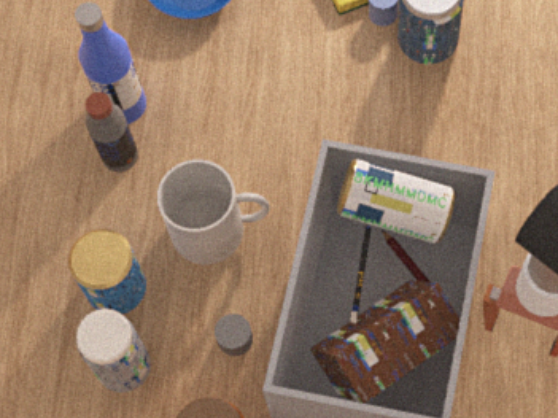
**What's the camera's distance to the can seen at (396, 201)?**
The range from the camera to the can seen at (396, 201) is 1.46 m.

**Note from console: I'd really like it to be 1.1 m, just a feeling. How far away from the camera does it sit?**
The camera depth at the can seen at (396, 201) is 1.46 m.

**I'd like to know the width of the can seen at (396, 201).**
The physical width of the can seen at (396, 201) comes out to 0.07 m.

